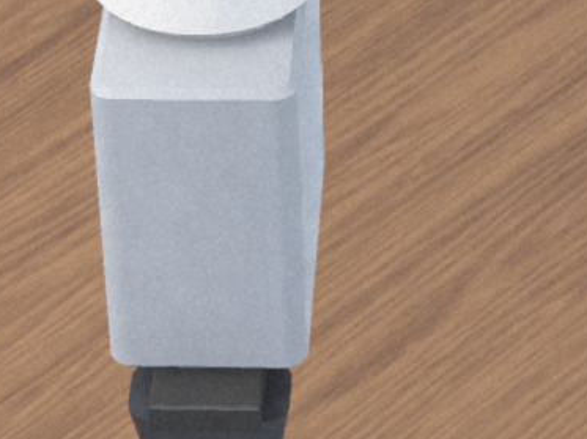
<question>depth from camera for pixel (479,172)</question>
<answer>101 cm.</answer>
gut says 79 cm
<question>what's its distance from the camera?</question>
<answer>101 cm.</answer>
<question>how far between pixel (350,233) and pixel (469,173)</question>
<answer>4 cm.</answer>
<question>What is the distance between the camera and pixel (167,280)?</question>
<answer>64 cm.</answer>
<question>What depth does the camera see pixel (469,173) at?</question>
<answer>101 cm.</answer>
